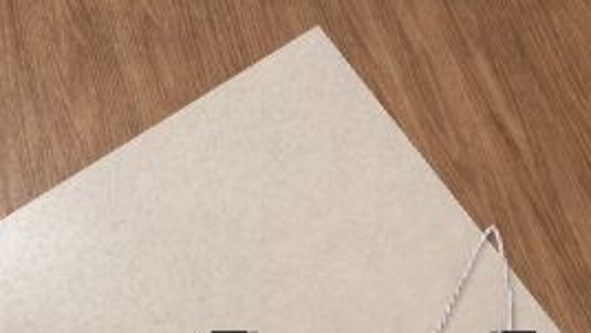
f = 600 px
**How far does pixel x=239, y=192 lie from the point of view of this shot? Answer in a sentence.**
I'd say 44 centimetres.

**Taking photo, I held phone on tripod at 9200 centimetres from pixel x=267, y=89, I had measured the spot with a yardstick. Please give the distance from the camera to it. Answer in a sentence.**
It looks closer to 47 centimetres, so I'd double-check that 9200 centimetres.

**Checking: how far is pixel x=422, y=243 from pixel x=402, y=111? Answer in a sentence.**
They're about 10 centimetres apart.

